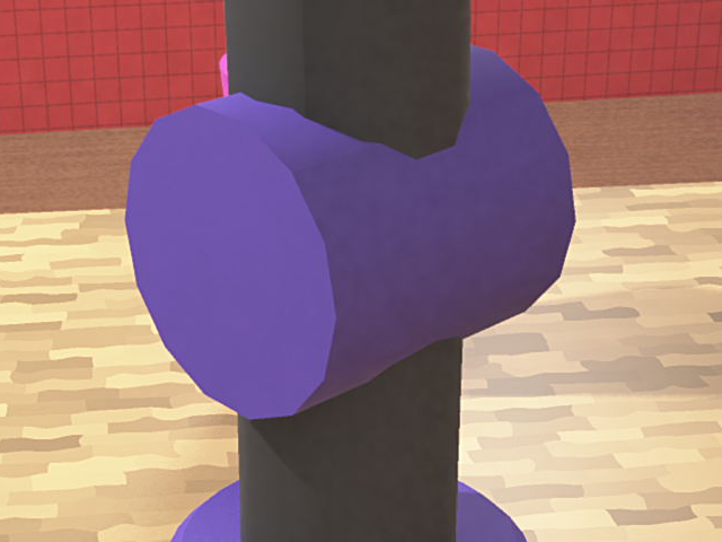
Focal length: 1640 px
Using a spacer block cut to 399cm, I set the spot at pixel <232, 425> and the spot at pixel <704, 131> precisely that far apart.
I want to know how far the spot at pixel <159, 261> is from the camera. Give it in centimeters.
45.9

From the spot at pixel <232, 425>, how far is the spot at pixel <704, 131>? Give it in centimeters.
399

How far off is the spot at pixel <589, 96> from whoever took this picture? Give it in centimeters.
475.6

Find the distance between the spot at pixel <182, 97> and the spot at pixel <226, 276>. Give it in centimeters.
412.9

